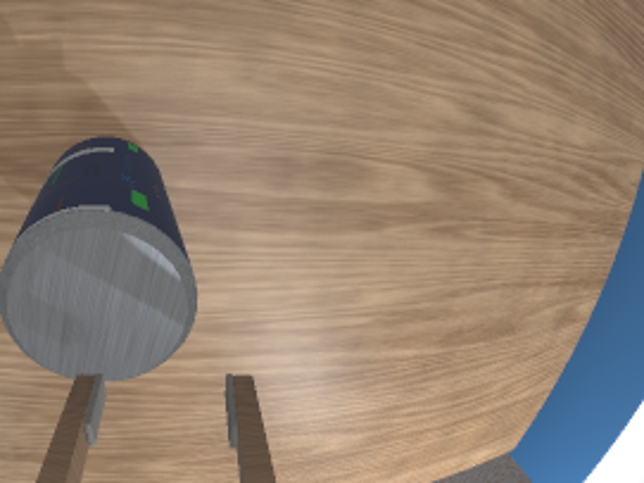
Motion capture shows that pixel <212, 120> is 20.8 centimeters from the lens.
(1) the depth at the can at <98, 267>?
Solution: 10.4 centimeters
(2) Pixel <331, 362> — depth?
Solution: 31.5 centimeters
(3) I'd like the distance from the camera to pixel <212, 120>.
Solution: 20.8 centimeters
